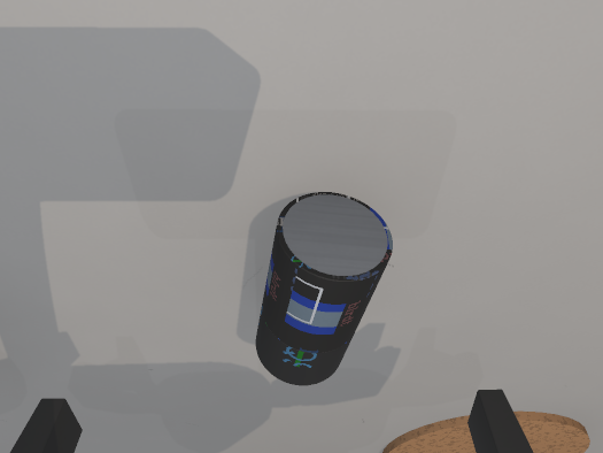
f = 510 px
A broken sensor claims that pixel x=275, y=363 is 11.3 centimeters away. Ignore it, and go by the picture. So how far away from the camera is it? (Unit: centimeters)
Maybe 13.4 centimeters.

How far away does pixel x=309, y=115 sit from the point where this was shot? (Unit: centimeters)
That's 10.4 centimeters.

